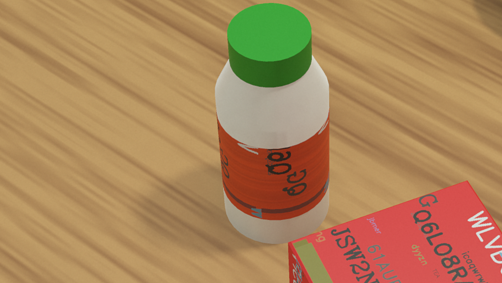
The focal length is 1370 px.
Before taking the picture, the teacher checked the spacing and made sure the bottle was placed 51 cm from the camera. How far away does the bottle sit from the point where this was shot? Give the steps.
Distance from the camera = 51.0 cm (as stated)
There's nothing to calculate: the depth is 51.0 cm.
